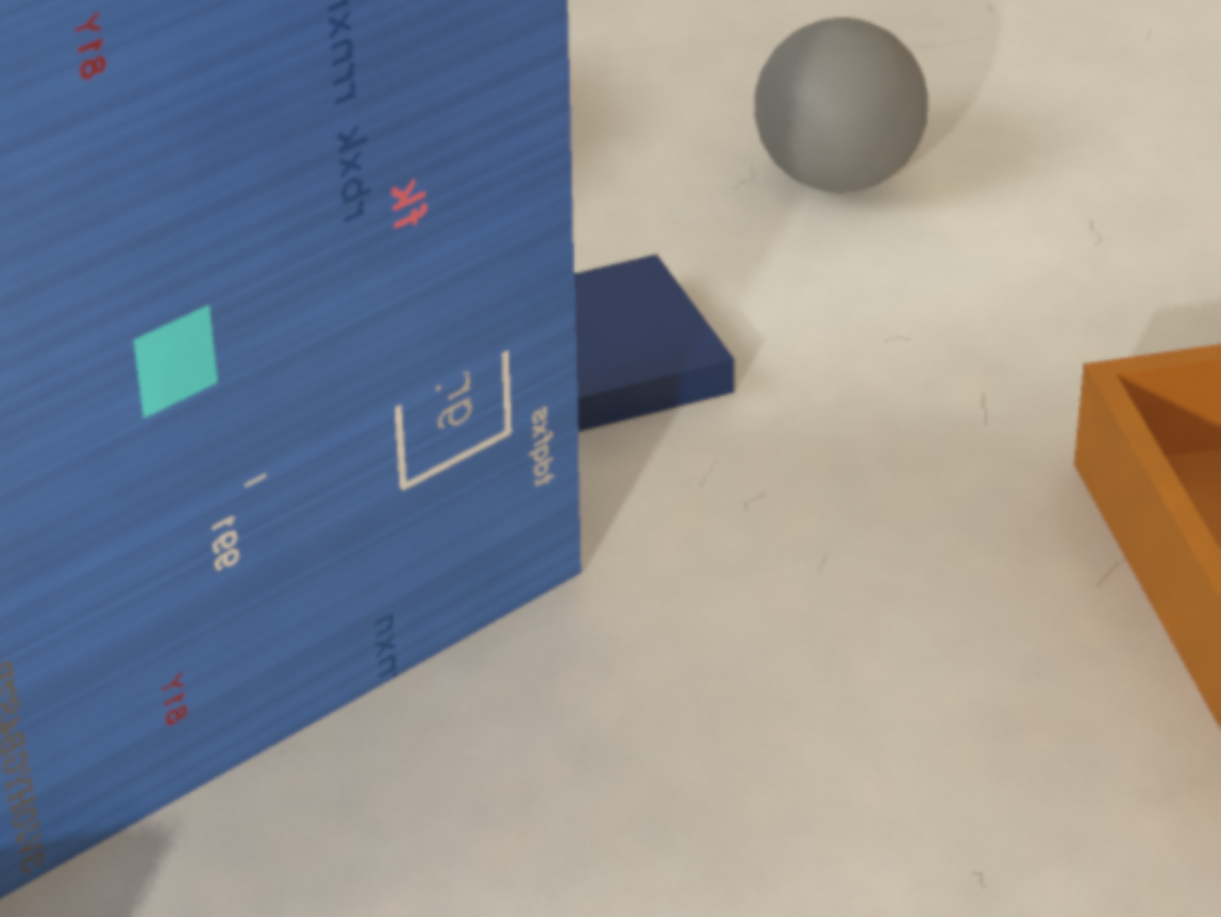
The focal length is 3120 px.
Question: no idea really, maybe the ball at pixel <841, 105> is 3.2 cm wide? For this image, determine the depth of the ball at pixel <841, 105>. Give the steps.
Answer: True span ~ 4.1 cm
Endpoints: (754, 105), (926, 105)
Span in pixels = 926 - 754 = 172 px
Depth = focal length * true span / span in pixels = 3120 * 4.1 / 172 = 74.4 cm
